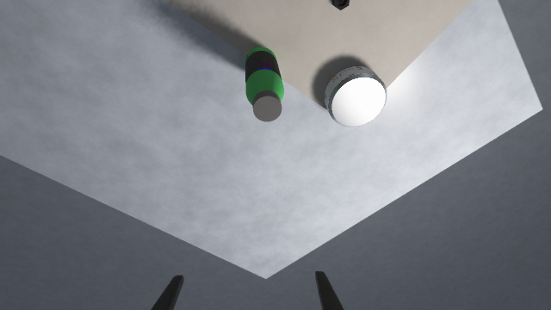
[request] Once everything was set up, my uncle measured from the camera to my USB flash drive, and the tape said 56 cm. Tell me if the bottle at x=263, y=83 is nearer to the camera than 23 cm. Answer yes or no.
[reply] no
